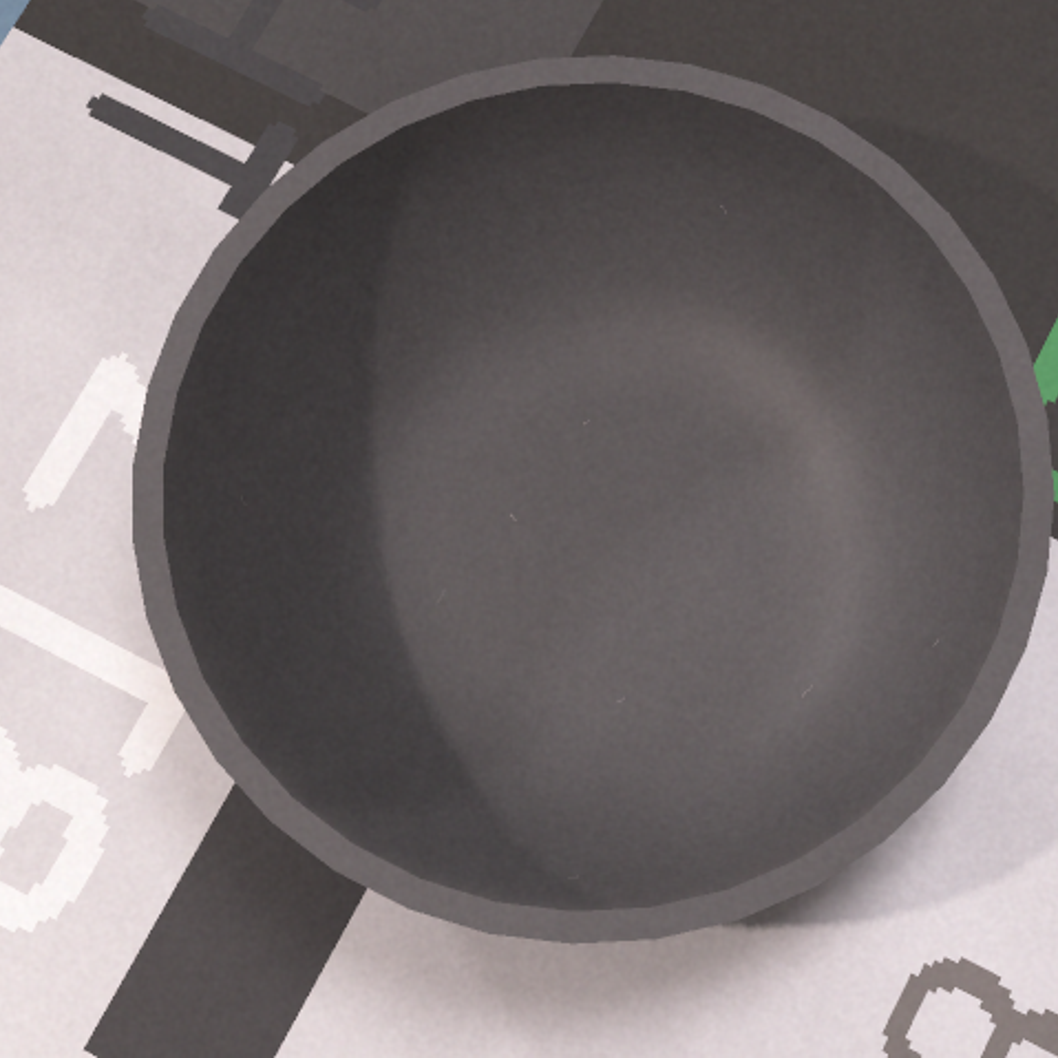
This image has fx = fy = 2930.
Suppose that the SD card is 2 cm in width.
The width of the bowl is 9 cm.
